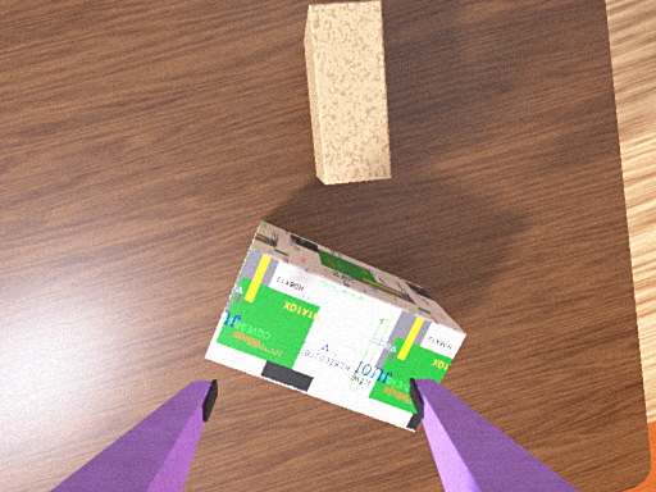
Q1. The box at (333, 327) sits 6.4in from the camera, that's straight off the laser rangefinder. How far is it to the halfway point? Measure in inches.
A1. 3.2

